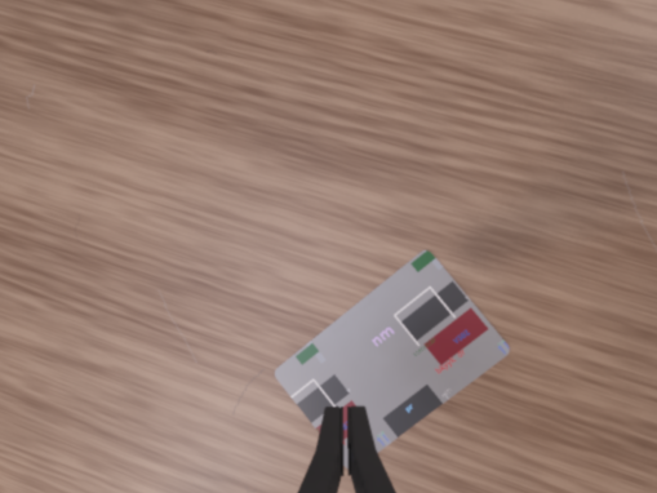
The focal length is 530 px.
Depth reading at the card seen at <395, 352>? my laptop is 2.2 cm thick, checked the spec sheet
22.1 cm

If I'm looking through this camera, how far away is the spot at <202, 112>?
23.2 cm

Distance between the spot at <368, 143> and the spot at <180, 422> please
14.9 cm

